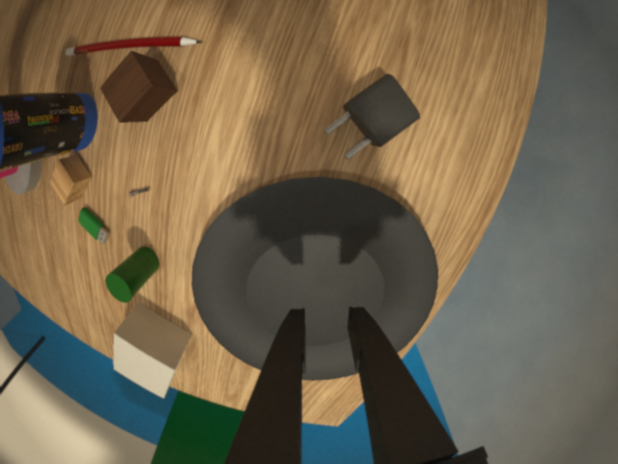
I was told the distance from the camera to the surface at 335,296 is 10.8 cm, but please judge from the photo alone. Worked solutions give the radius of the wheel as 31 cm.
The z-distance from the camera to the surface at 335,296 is 19.3 cm.
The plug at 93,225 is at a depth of 16.5 cm.
